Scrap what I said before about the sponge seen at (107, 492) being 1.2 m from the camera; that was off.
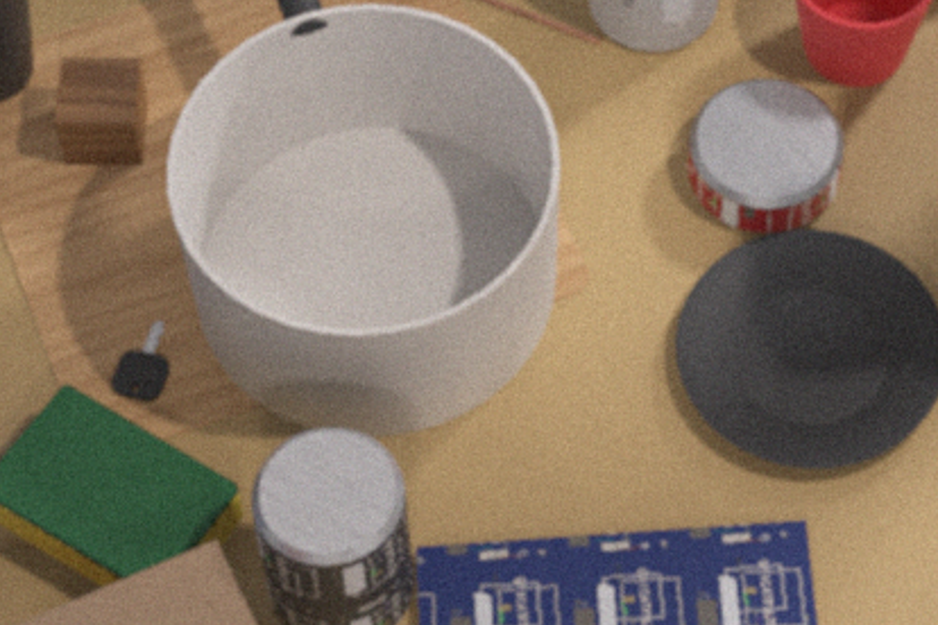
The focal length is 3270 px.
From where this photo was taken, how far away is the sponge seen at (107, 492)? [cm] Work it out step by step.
Physical size ≈ 11.2 cm
Edges: (15, 442), (194, 549)
Size in pixels = √((194 - 15)² + (549 - 442)²) = 209 px
Distance from the camera = focal length · physical size / size in pixels = 3270 · 11.2 / 209 = 175.2 cm
